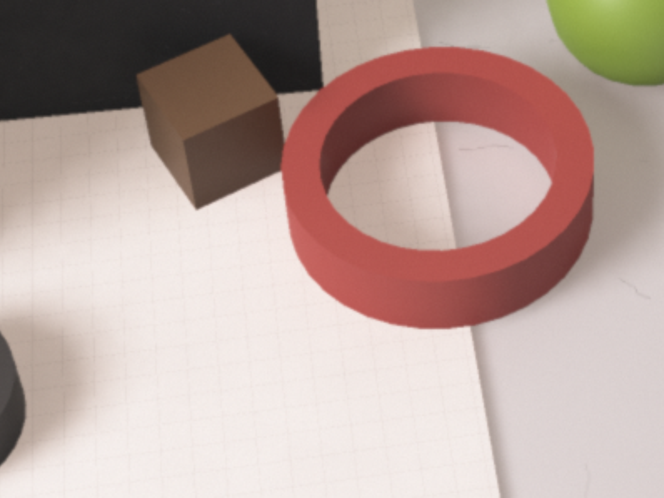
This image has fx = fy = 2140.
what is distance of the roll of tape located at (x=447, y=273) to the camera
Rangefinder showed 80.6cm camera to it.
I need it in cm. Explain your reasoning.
Distance from the camera: about 80.6 cm (as stated)
There's nothing to calculate: the depth is 80.6 cm.
